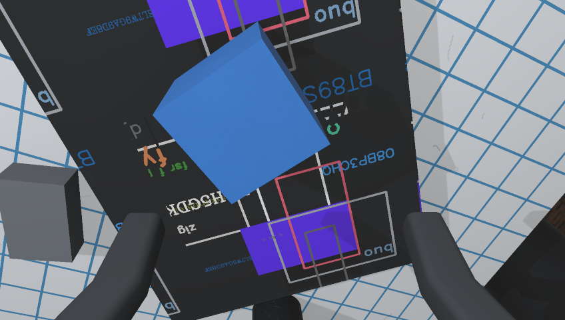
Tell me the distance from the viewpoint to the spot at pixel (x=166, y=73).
13.1 cm.
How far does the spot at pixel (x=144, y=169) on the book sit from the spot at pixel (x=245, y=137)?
6.2 cm.
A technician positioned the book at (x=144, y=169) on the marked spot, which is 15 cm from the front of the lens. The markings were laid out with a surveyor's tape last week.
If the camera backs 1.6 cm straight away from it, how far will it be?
16.6 cm.
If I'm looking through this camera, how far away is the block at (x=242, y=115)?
10.5 cm.
